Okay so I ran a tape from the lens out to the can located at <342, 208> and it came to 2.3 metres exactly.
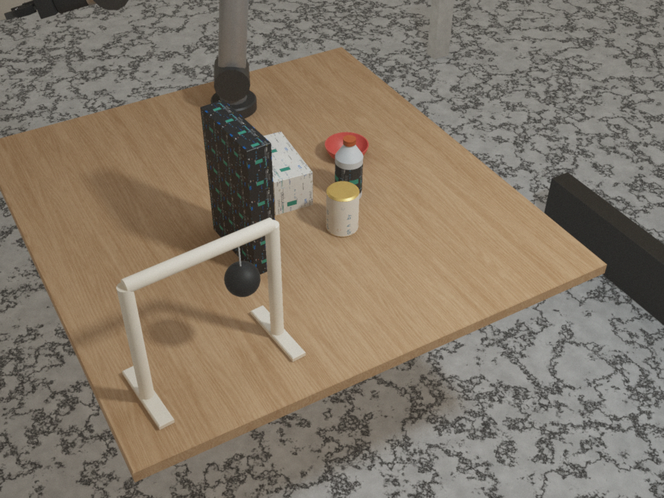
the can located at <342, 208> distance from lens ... 2.3 metres
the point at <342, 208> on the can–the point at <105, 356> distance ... 0.73 metres
